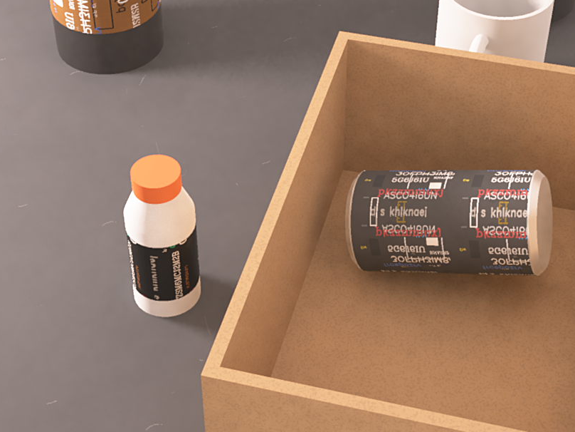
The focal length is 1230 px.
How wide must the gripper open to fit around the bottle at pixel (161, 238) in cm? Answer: ~4.2 cm.
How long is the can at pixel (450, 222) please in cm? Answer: ~13.1 cm.
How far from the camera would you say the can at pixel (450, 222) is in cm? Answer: ~75.5 cm.
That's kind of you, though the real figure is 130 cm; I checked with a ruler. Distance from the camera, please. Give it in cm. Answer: 130 cm.
